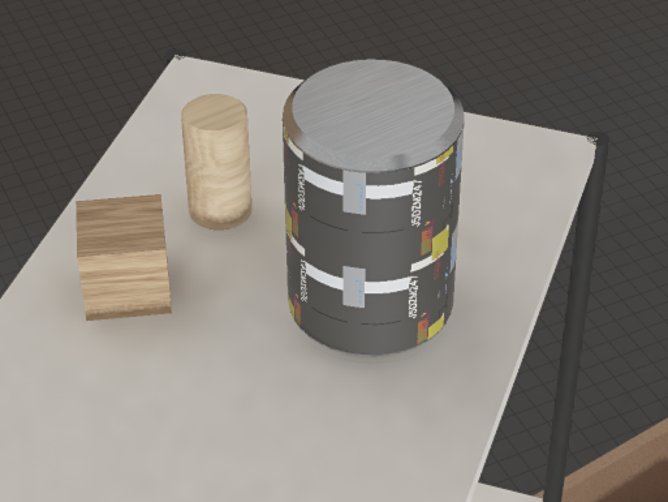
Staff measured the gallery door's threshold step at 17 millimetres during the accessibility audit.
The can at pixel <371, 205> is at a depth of 663 millimetres.
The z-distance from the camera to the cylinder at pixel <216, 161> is 759 millimetres.
